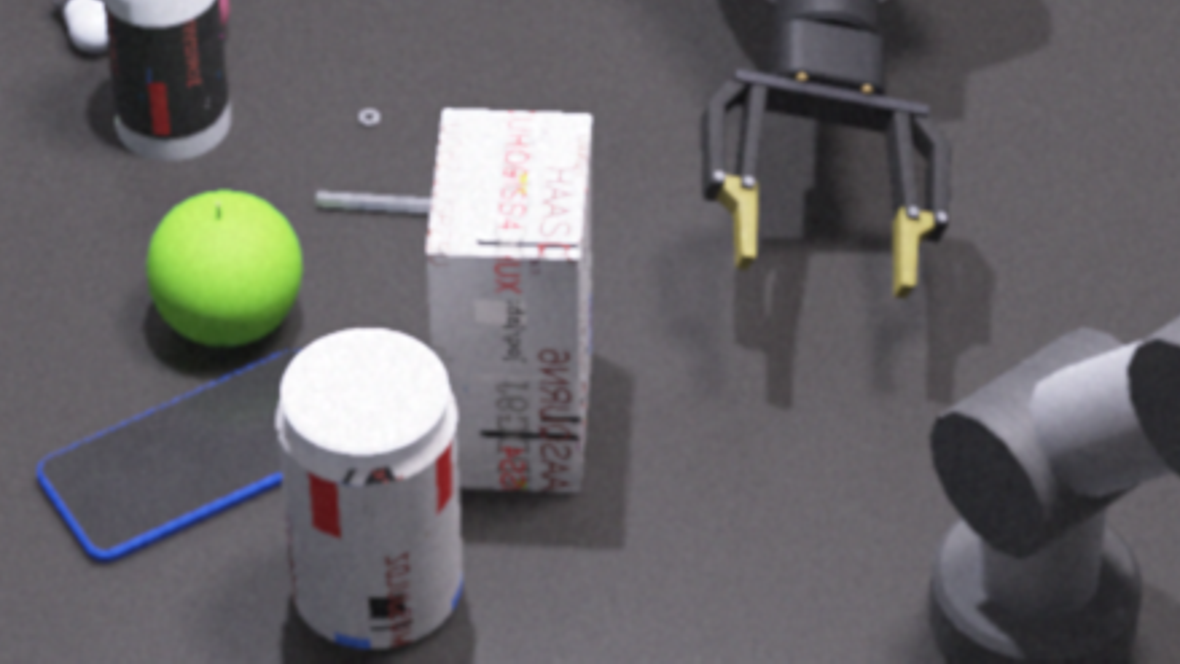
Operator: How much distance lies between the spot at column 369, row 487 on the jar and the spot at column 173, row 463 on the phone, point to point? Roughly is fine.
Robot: Approx. 0.2 m
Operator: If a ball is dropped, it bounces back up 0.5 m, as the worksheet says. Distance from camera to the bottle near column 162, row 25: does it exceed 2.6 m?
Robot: No
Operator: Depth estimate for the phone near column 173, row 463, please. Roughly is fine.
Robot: Approx. 1.9 m
